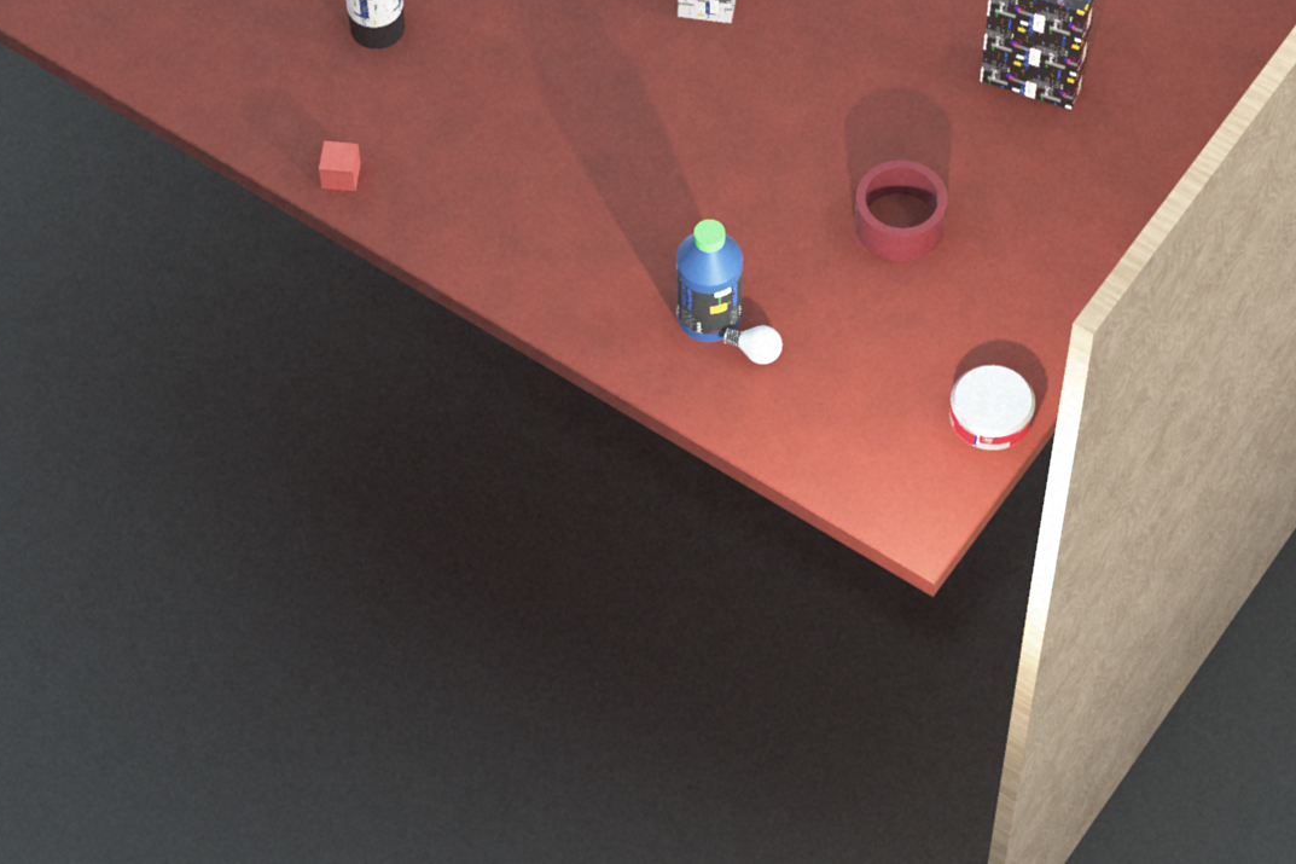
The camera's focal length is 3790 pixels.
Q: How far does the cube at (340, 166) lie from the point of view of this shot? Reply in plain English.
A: The camera sees the cube at (340, 166) at a depth of 3.98 m.
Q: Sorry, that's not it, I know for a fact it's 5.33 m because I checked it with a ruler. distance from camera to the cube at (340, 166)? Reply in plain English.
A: Relative to the camera, the cube at (340, 166) sits at a depth of 5.33 m.
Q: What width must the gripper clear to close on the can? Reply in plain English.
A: The width of the can is 0.11 m.
